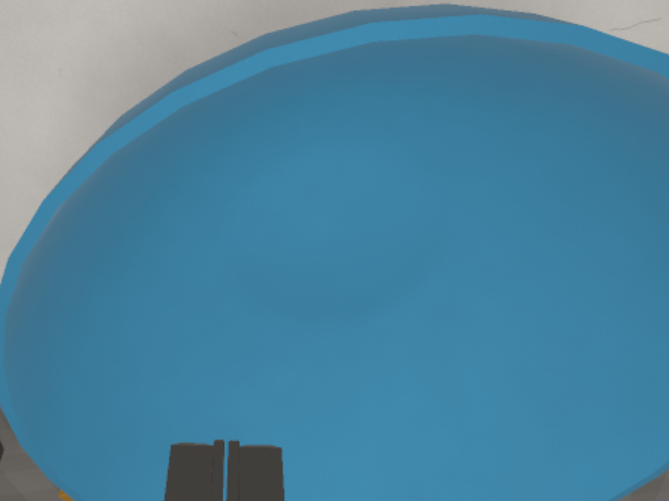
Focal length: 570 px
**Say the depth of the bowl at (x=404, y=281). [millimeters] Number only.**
227

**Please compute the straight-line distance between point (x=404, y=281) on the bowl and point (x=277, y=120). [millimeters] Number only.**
86

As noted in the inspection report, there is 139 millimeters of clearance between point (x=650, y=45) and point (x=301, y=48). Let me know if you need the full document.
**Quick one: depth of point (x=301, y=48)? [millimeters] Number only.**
94

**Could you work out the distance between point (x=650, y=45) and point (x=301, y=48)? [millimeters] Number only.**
139

